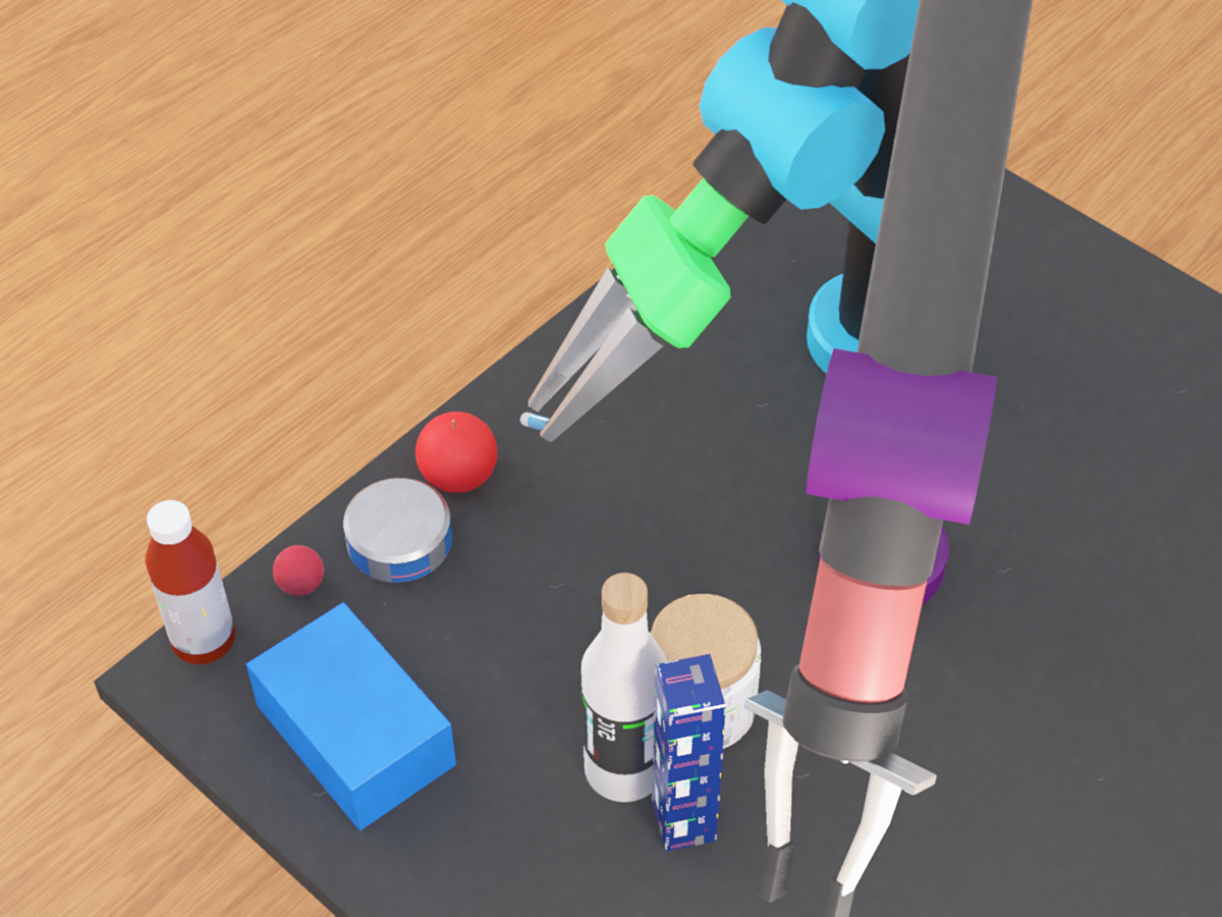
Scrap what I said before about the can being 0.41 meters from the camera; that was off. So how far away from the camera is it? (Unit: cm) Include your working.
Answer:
Physical size ≈ 8.3 cm
Endpoints: (346, 536), (450, 524)
Apparent size = √((450 - 346)² + (536 - 524)²) = 105 px
Focal length ≈ 2070 px
Depth = focal length × physical size / apparent size = 2070 × 8.3 / 105 = 163.6 cm
